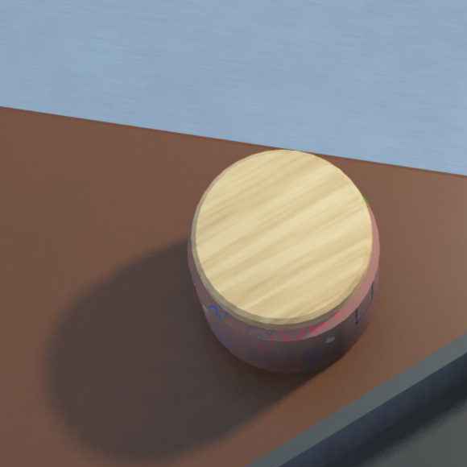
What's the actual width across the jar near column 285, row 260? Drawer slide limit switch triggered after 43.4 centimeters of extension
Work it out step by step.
Distance ≈ 77.9 cm
Edges: (194, 284), (378, 238)
Apparent size = √((378 - 194)² + (284 - 238)²) = 190 px
Focal length ≈ 1880 px
Actual size = distance · apparent size / focal length = 77.9 · 190 / 1880 = 7.9 cm
